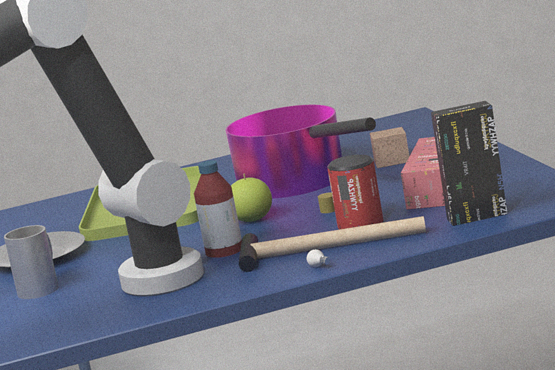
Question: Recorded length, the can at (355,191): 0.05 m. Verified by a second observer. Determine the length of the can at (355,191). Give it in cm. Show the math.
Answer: Real size = 5.0 cm, as given
There's nothing to calculate: the length is 5.0 cm.
